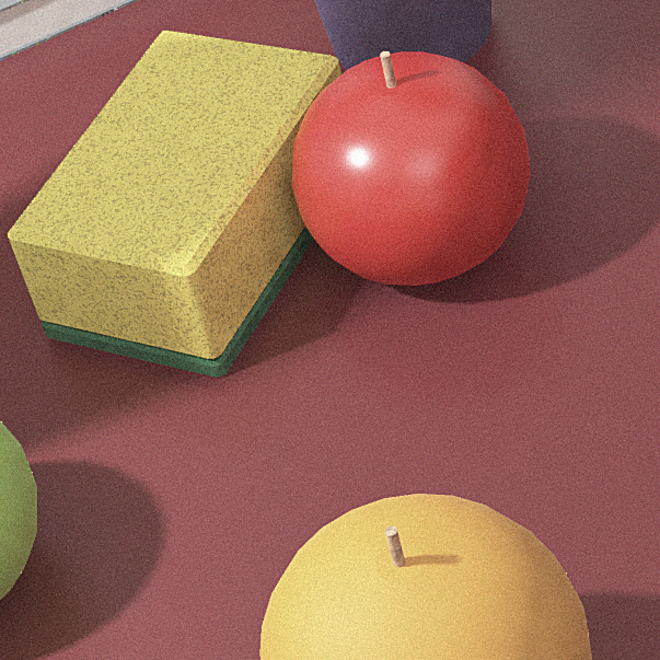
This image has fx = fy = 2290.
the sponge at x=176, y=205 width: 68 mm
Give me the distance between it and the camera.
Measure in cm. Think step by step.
Real span ~ 6.8 cm (given)
Opposite edges: (59, 166), (303, 223)
Apparent span = sqrt((303 - 59)**2 + (223 - 166)**2) = 251 px
Depth = focal length * real span / apparent span = 2290 * 6.8 / 251 = 62.0 cm
